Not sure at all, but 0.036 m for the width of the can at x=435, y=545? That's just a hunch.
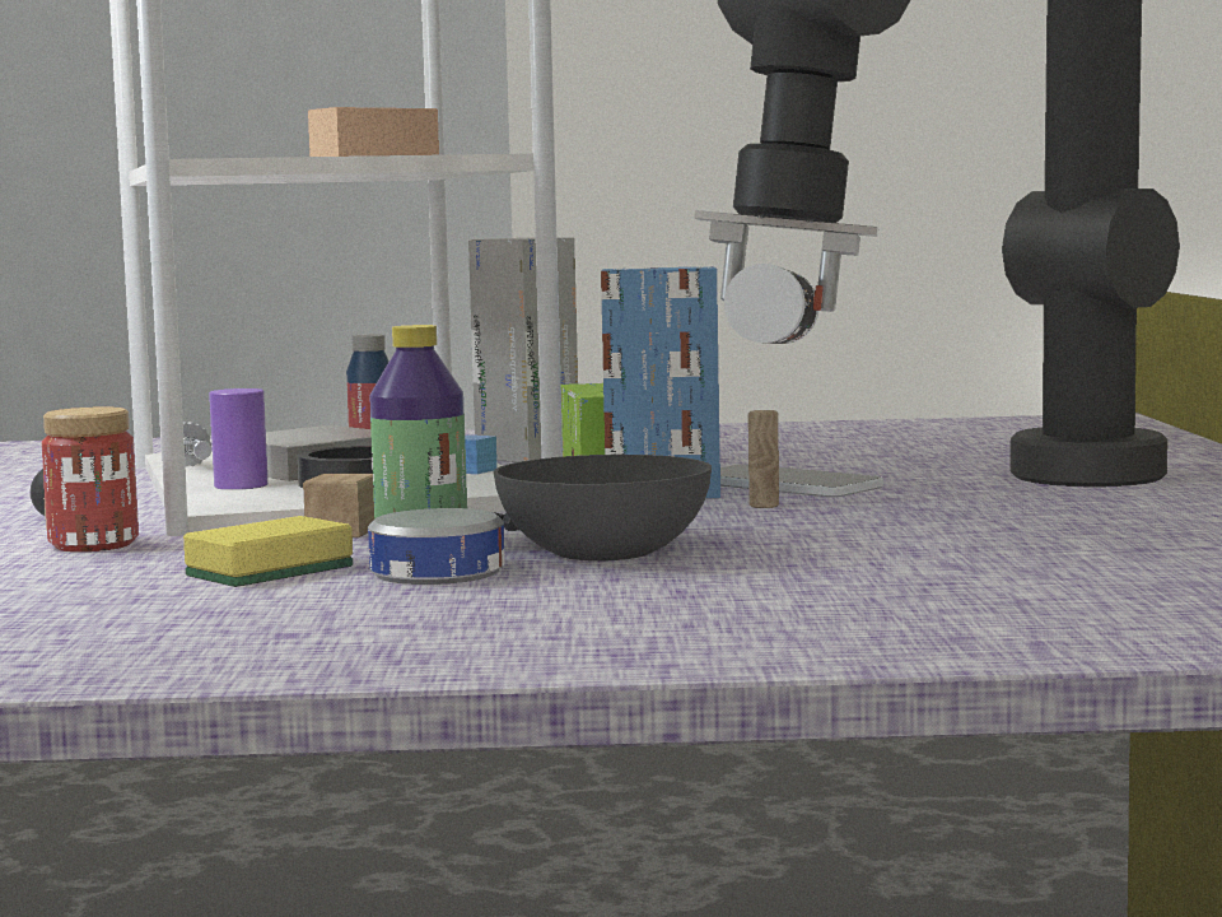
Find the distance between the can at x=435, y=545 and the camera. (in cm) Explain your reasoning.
Physical size: about 8.2 cm
Edge pixels: (369, 546), (503, 546)
Size in pixels = 503 - 369 = 134 px
Focal length: about 1910 px
Depth = focal length * physical size / size in pixels = 1910 * 8.2 / 134 = 116.9 cm
